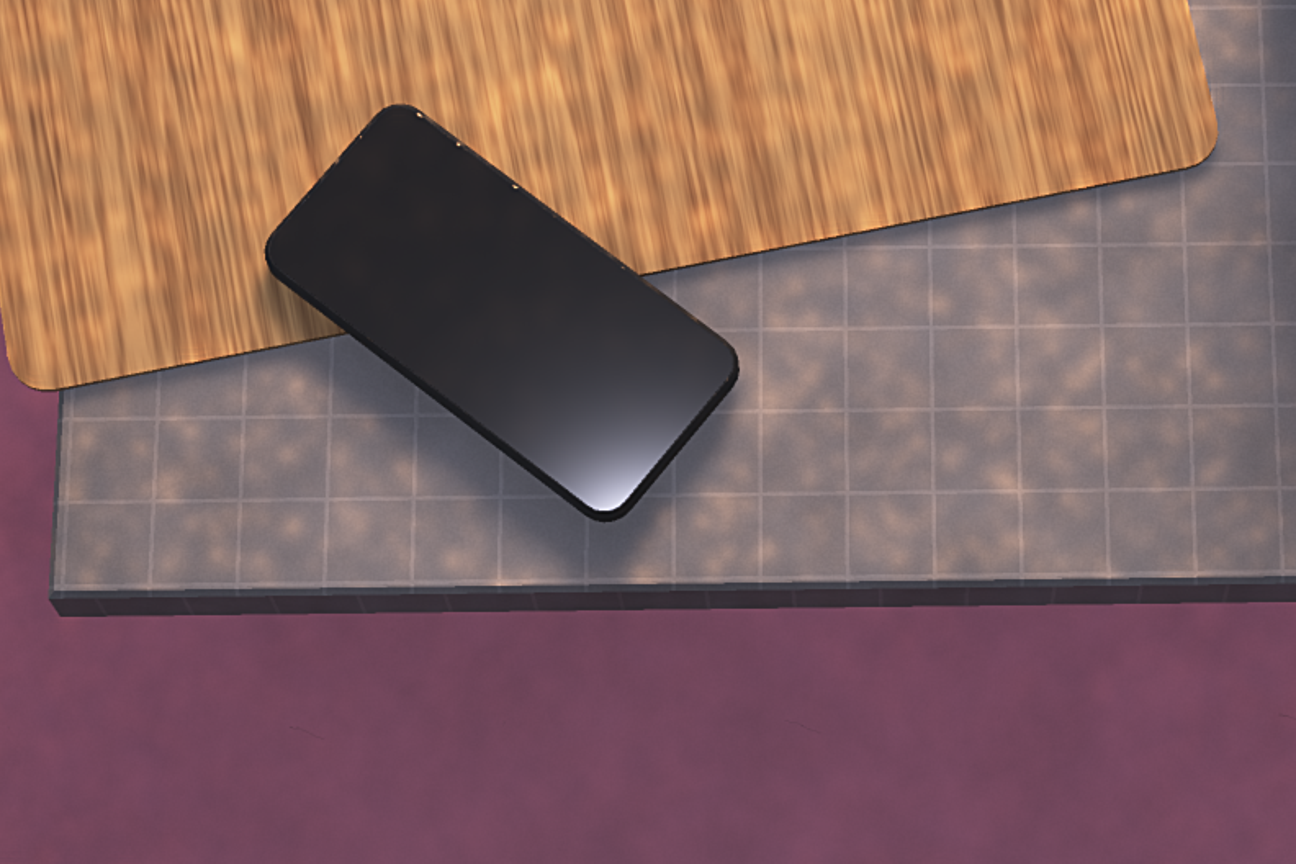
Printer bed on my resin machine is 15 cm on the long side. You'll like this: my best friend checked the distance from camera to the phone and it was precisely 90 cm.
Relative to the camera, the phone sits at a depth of 90 cm.
